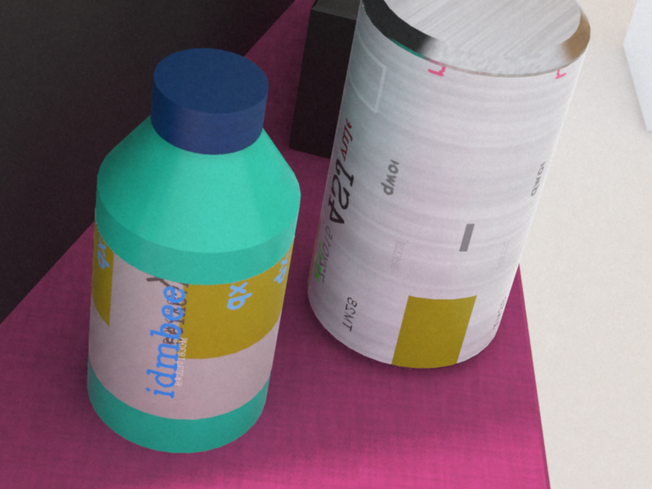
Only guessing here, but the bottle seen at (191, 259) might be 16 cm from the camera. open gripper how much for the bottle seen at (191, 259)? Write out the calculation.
Distance ~ 37.8 cm
Endpoints: (93, 244), (290, 256)
Span in pixels = sqrt((290 - 93)**2 + (256 - 244)**2) = 197 px
Focal length ~ 1370 px
Physical span = distance * span in pixels / focal length = 37.8 * 197 / 1370 = 5.4 cm
